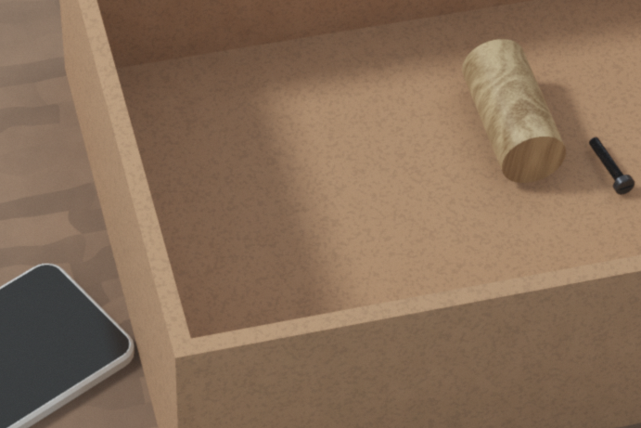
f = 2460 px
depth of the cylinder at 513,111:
50.5 inches
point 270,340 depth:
42.3 inches
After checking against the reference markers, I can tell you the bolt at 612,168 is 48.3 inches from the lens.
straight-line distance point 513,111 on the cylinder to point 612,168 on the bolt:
2.3 inches
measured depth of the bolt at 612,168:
48.3 inches
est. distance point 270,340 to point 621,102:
12.7 inches
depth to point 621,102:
49.9 inches
